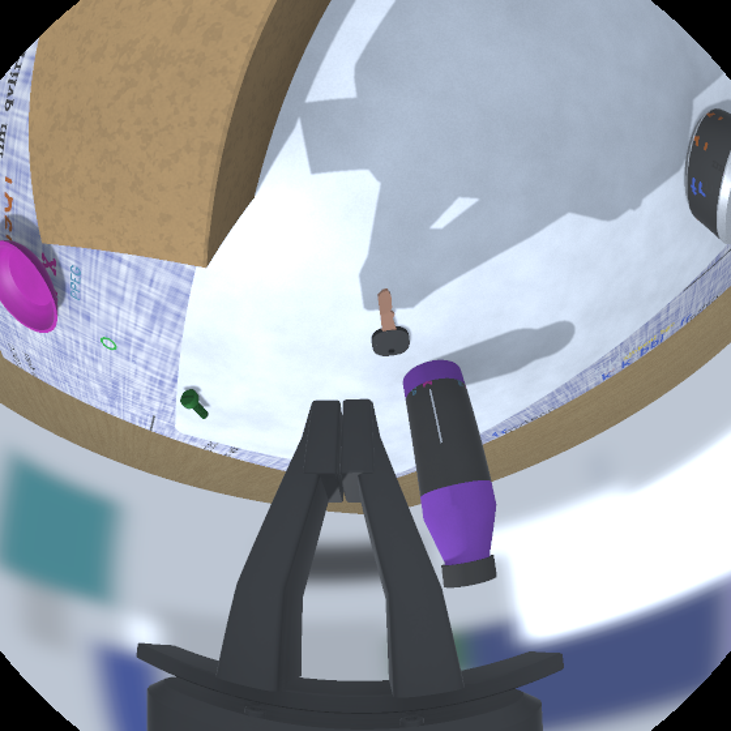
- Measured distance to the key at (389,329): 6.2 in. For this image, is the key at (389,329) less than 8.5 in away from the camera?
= Yep
